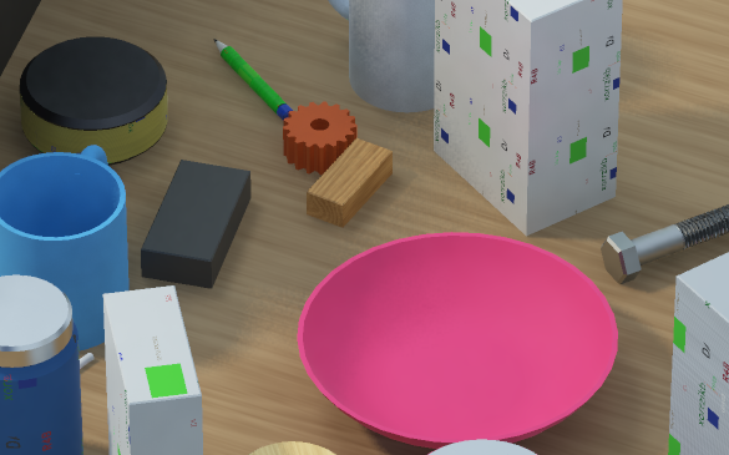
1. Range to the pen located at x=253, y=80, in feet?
roughly 11.2 feet
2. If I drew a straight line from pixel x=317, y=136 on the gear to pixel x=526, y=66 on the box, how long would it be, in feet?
roughly 0.5 feet
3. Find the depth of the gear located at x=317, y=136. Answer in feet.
roughly 11 feet
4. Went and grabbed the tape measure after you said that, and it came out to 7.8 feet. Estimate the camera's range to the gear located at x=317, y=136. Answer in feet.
7.8 feet
